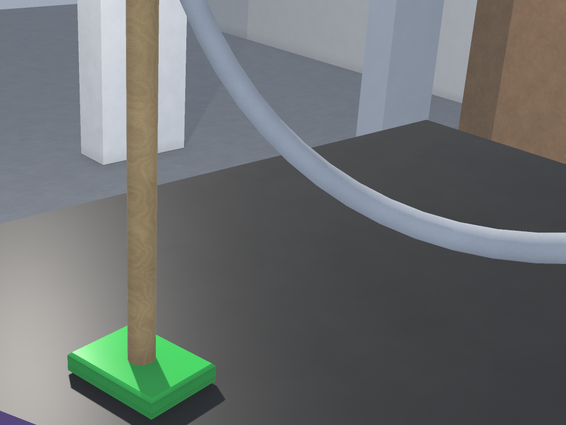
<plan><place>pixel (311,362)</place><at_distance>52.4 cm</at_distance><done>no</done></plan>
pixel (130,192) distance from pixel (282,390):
15.9 cm
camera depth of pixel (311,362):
58.2 cm
